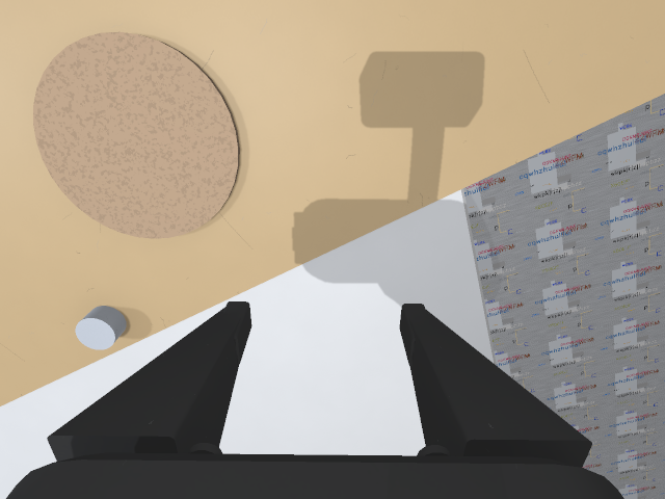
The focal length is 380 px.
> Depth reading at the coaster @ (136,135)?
18.3cm
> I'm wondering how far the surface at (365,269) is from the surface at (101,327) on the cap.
15.3cm
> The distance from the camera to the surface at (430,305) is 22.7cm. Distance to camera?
22.7cm
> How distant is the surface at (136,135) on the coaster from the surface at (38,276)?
10.6cm
